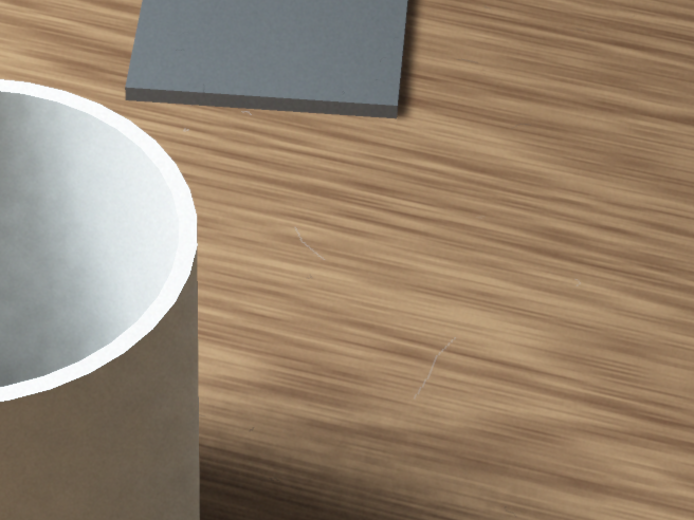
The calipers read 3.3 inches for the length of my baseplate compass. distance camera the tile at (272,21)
26.2 inches

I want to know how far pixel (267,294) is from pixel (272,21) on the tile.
3.2 inches

